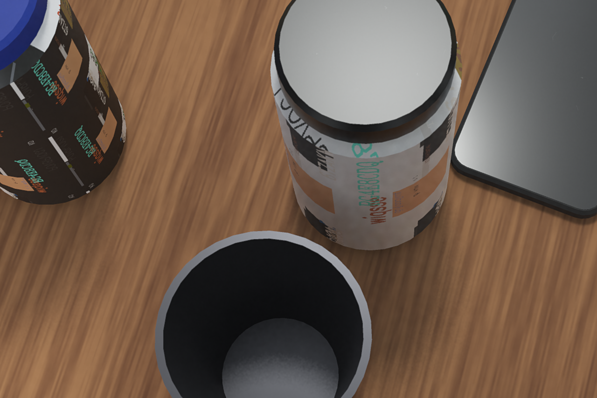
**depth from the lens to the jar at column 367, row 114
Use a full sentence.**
The camera is separated from the jar at column 367, row 114 by 42.6 cm.

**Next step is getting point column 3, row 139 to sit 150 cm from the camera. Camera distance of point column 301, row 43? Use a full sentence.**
Point column 301, row 43 is at a depth of 43.6 cm.

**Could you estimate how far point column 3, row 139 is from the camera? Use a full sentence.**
The depth of point column 3, row 139 is 49.1 cm.

